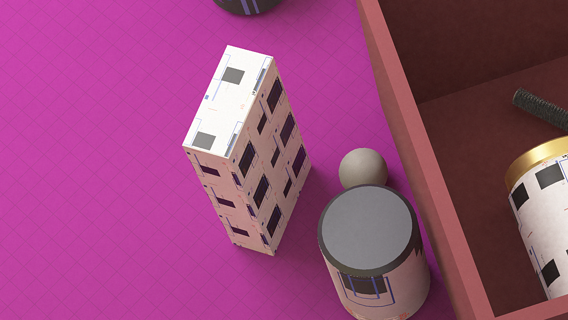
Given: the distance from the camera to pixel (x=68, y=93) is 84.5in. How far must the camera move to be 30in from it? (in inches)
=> 54.5in
